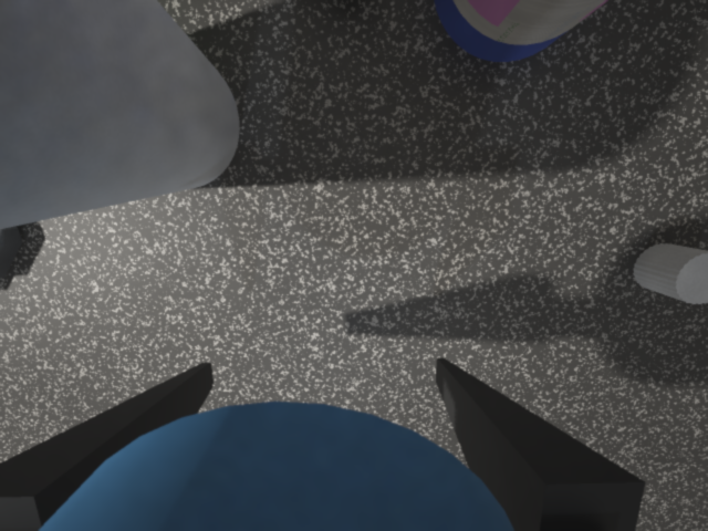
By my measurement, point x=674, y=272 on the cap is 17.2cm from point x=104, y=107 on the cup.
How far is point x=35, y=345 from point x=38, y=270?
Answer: 3.9cm
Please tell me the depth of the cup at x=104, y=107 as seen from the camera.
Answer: 4.9cm
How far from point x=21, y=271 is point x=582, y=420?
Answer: 26.9cm
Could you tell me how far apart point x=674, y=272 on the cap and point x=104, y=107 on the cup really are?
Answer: 17.2cm
